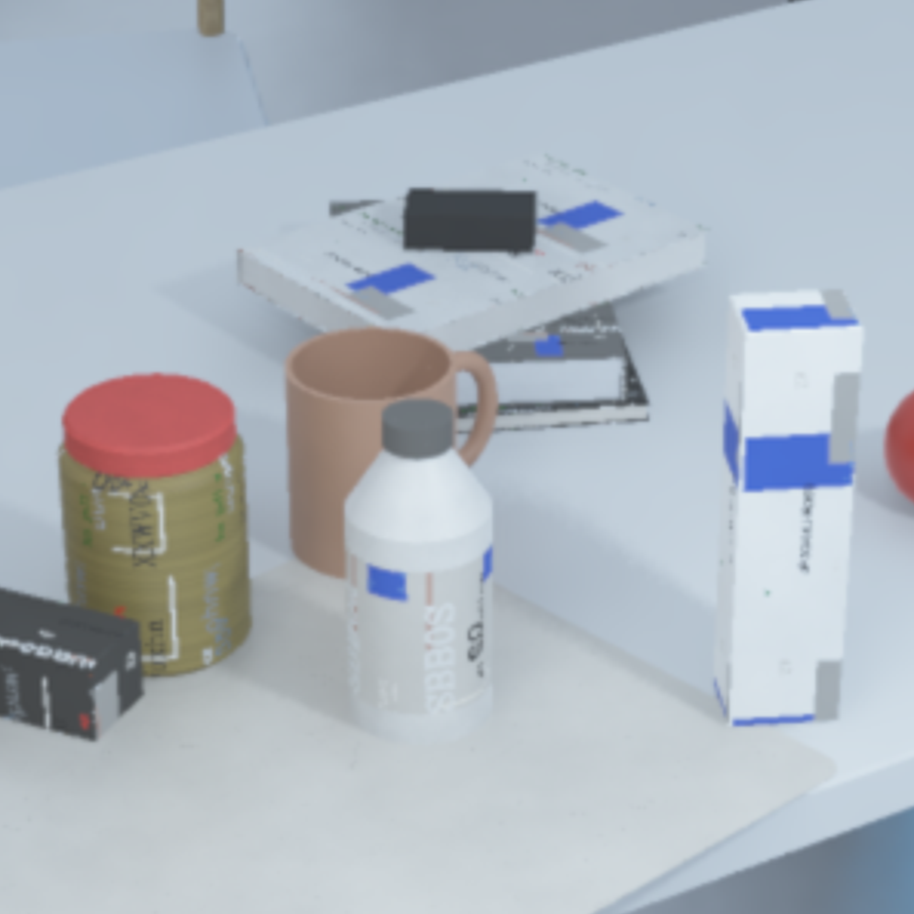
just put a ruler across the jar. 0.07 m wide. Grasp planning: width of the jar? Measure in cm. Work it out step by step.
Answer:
Actual size ≈ 7.0 cm (your figure)
No estimate is needed, so the answer is 7.0 cm.
